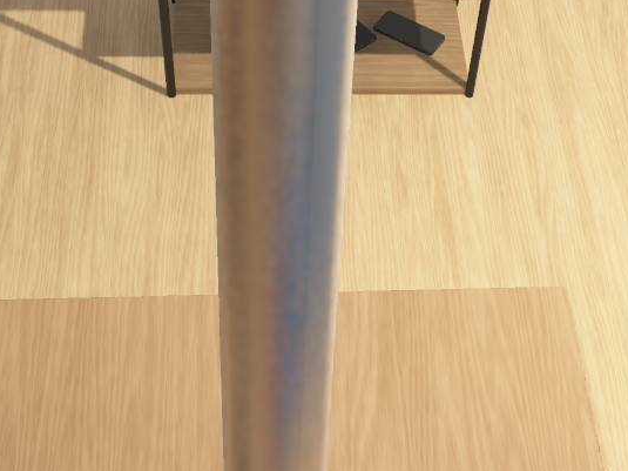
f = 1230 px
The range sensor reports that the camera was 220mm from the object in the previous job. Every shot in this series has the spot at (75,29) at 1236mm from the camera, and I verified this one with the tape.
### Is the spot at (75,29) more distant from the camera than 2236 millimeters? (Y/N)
N

